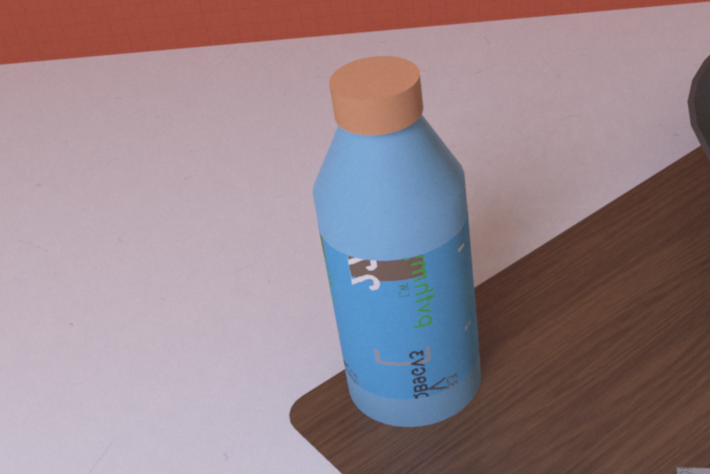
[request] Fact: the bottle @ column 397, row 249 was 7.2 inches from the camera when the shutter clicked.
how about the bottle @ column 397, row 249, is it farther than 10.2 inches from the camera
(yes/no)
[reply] No
